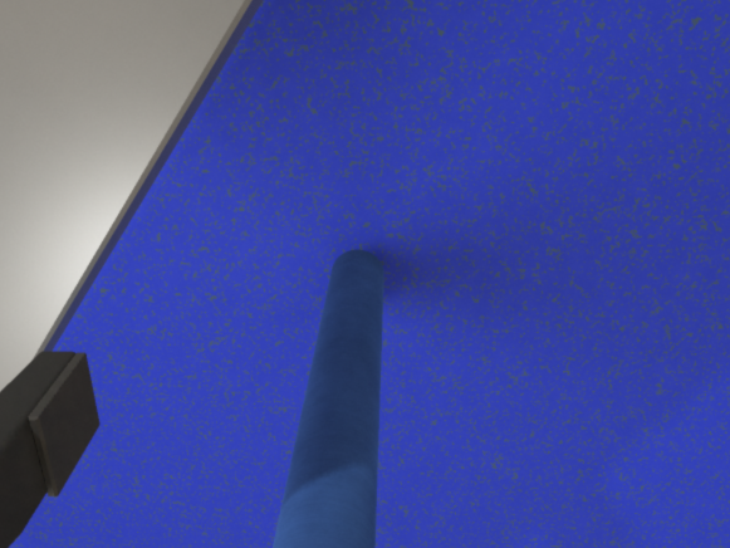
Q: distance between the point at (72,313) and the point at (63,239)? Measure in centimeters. 5.5
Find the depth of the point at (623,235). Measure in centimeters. 103.9
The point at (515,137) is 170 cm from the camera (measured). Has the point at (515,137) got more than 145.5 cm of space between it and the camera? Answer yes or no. Yes.
